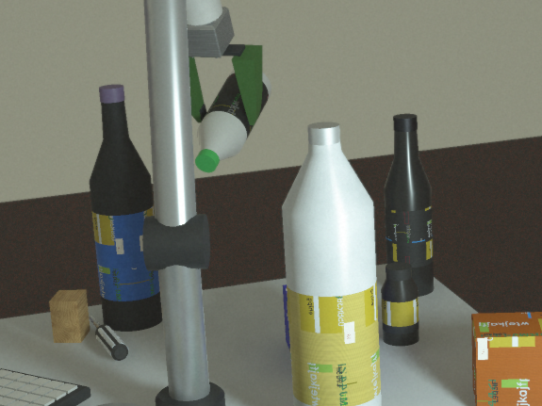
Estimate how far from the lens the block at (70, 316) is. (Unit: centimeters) 155 centimetres.
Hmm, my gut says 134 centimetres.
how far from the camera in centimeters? 155 centimetres.
